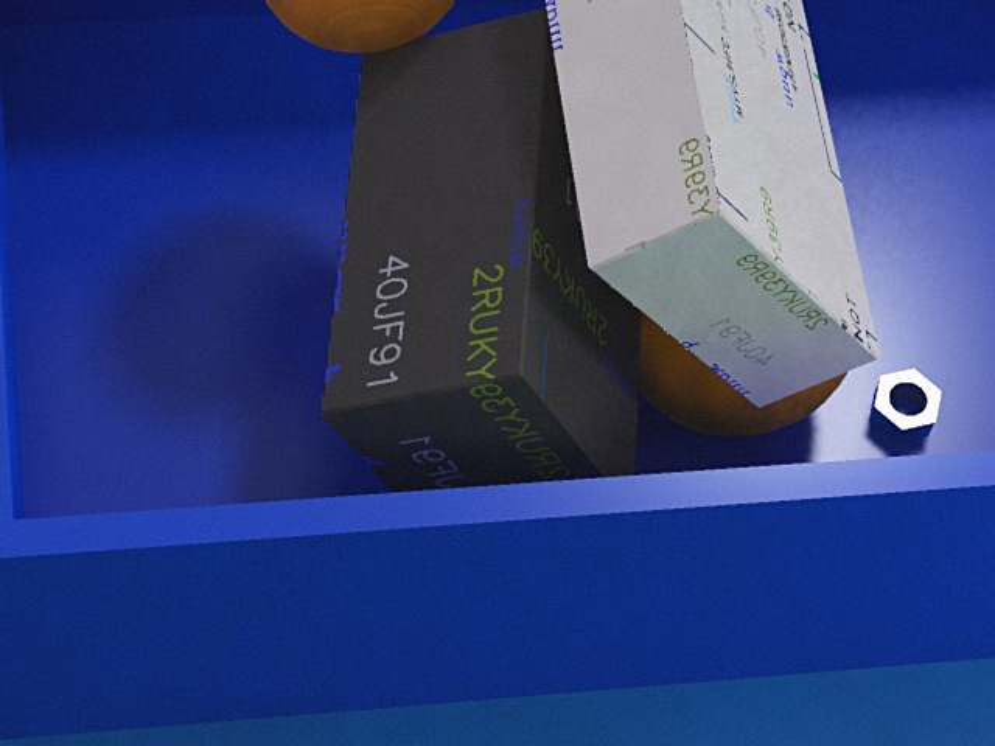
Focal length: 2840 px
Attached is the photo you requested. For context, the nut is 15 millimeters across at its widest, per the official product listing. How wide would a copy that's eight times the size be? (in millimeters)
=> 120
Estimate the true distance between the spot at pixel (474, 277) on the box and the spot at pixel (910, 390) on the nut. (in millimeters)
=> 139
